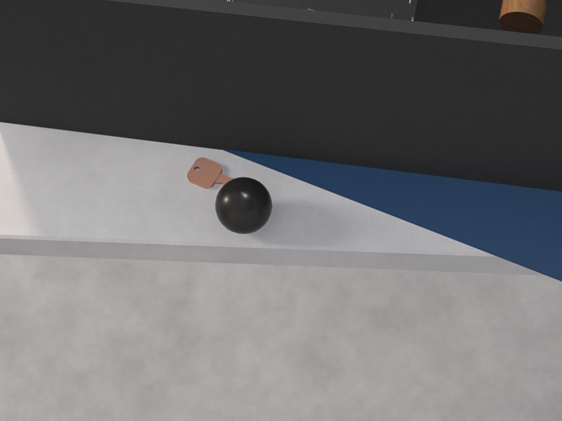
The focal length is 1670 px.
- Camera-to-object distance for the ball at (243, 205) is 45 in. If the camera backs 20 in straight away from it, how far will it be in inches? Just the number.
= 65
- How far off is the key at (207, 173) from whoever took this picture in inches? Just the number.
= 47.2
